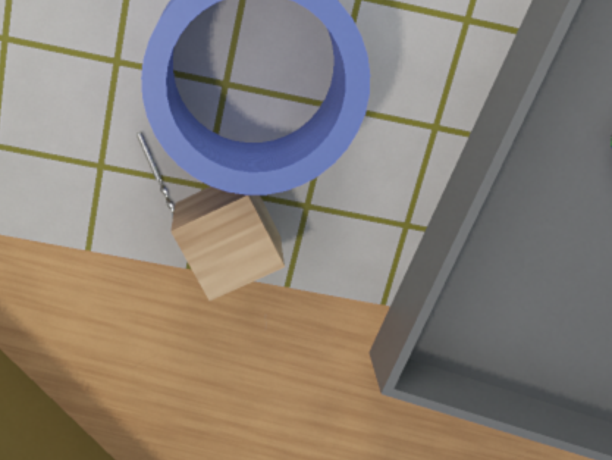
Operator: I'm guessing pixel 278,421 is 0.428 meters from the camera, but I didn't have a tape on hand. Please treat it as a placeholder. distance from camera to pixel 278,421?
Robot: Roughly 0.497 meters
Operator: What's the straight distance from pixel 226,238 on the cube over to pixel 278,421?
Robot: Roughly 0.135 meters
